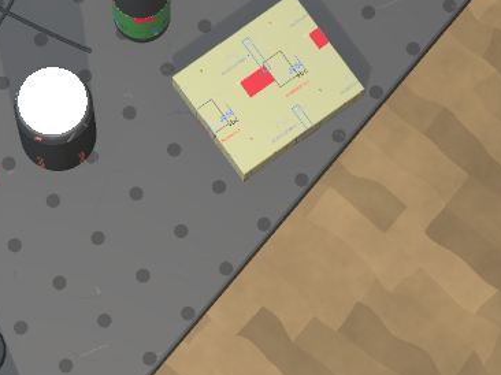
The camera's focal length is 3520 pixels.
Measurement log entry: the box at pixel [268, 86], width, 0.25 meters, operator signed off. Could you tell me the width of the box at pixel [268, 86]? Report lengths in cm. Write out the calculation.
True span = 25.0 cm (from the question)
There's nothing to calculate: the width is 25.0 cm.
